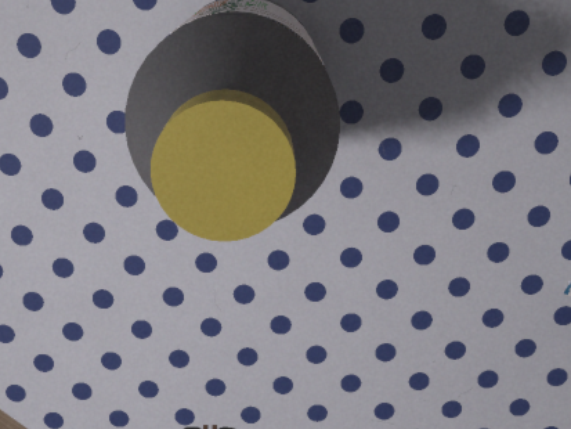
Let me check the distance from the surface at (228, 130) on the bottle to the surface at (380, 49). Somewhere around 14.8 cm.
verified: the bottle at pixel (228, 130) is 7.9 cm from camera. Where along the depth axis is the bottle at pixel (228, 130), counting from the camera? The stated value is 7.9 cm.
